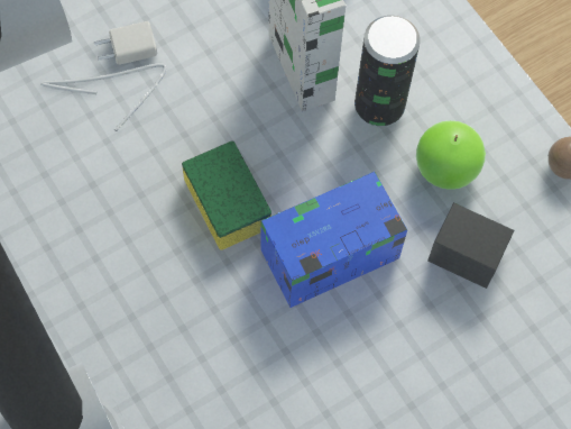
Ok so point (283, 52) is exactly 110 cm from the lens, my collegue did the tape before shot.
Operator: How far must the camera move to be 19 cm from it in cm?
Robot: 91 cm
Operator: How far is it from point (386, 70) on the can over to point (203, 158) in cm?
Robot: 17.7 cm
